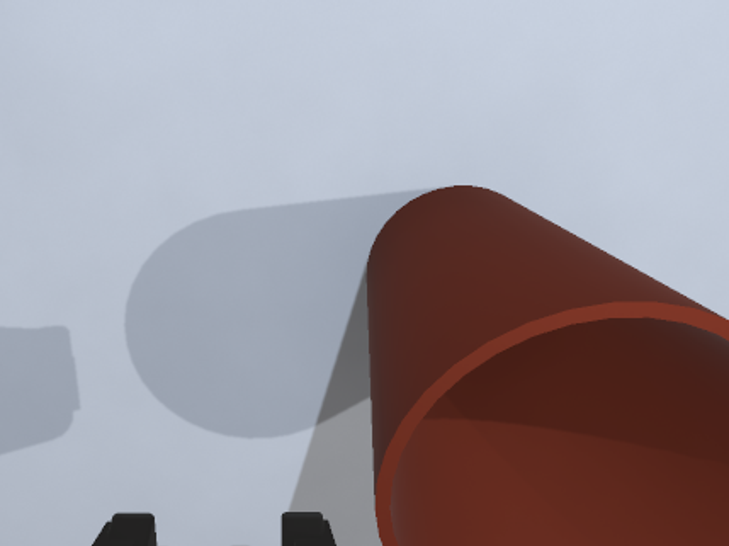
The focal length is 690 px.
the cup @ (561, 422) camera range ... 199 mm
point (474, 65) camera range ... 206 mm
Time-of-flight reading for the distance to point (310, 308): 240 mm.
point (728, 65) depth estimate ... 224 mm
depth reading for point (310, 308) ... 240 mm
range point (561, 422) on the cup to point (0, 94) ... 192 mm
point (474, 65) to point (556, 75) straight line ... 26 mm
